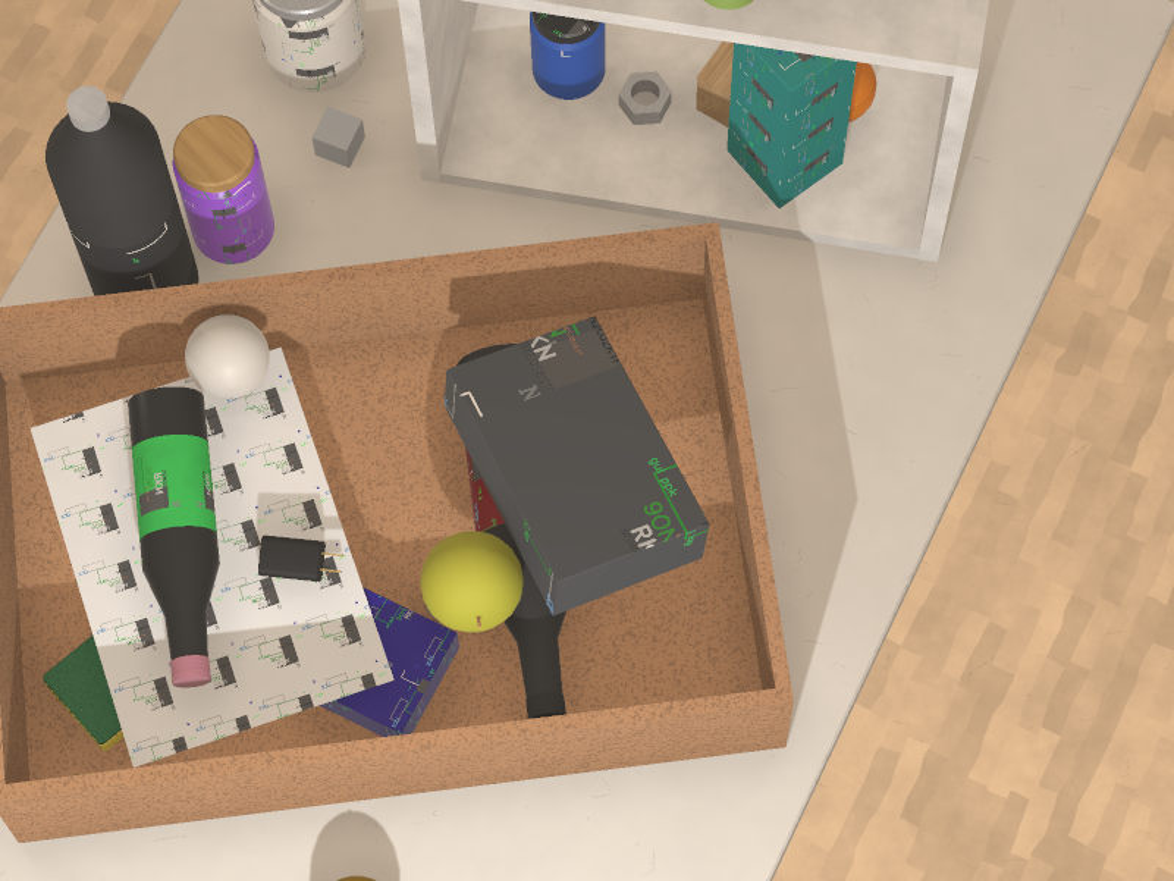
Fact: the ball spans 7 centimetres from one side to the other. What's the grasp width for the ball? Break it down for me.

Real span: about 7.0 cm (given)
No estimate is needed, so the answer is 7.0 cm.
